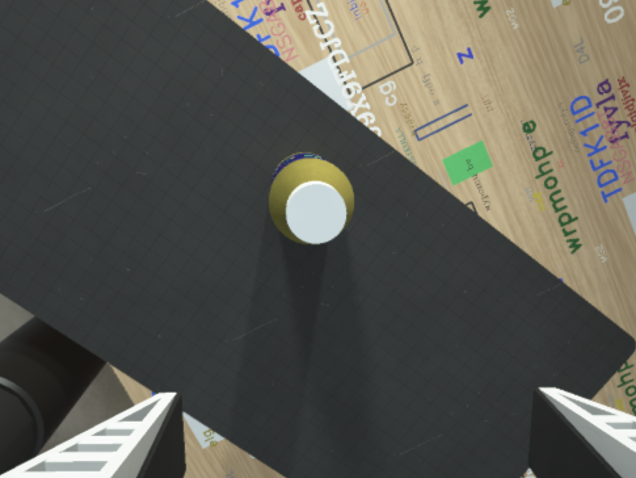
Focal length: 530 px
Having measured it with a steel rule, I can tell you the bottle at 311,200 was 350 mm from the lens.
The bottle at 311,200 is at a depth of 350 mm.
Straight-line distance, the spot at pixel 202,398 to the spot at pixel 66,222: 236 mm.
